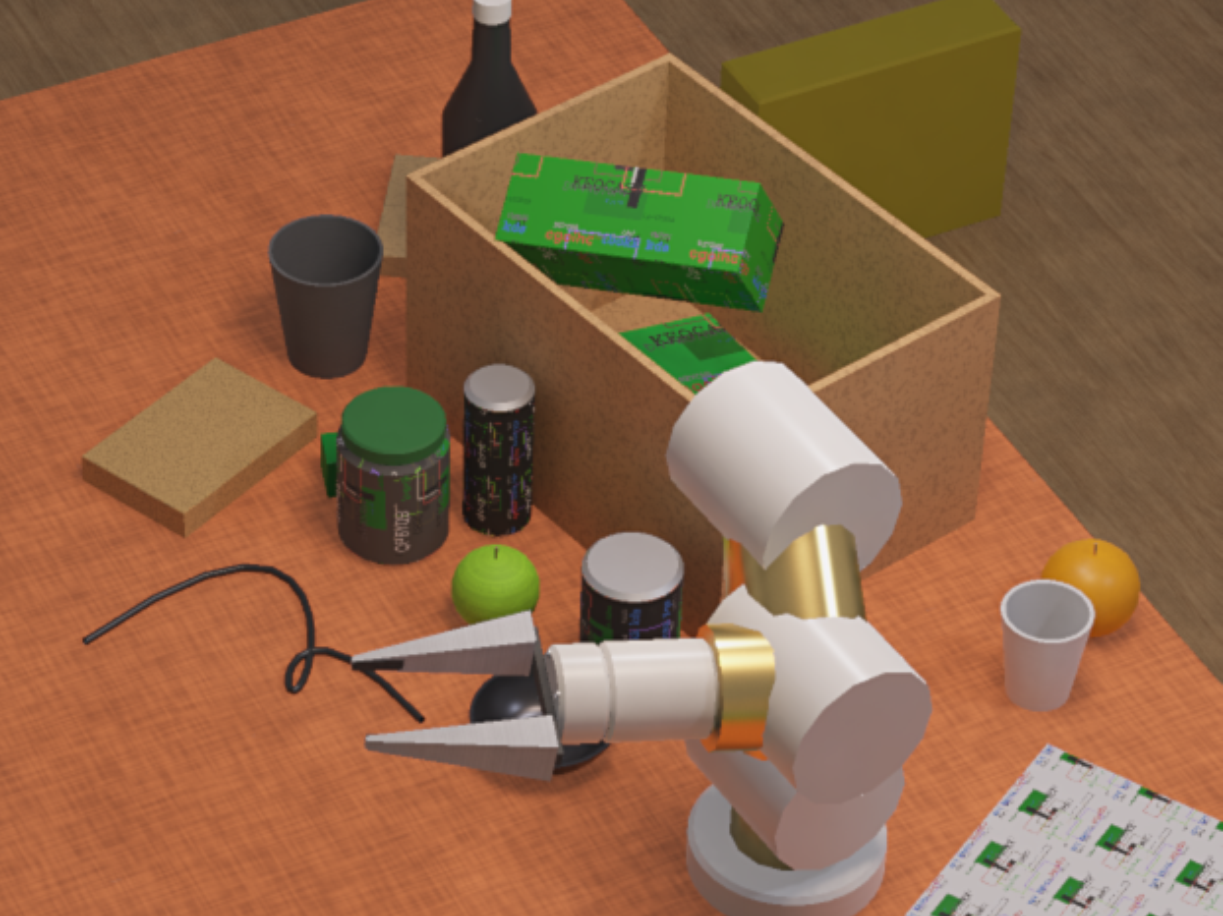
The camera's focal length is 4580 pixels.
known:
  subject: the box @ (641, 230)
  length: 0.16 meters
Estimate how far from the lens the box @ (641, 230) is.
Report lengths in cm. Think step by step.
True span = 16.0 cm (given)
Opposite edges: (502, 212), (776, 249)
Apparent span = √((776 − 502)² + (249 − 212)²) = 276 px
Depth = focal length × true span ÷ apparent span = 4580 × 16.0 ÷ 276 = 265.5 cm
